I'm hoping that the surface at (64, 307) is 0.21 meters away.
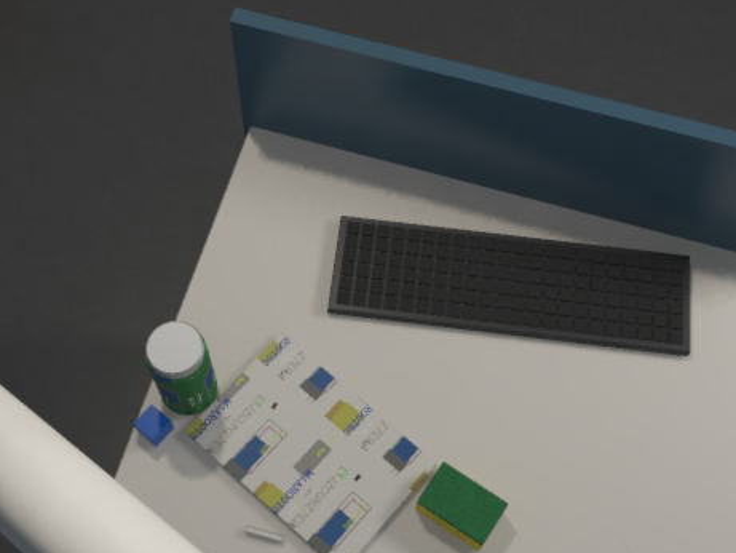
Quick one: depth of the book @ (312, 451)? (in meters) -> 1.25 meters
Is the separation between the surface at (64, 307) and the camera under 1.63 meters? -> no
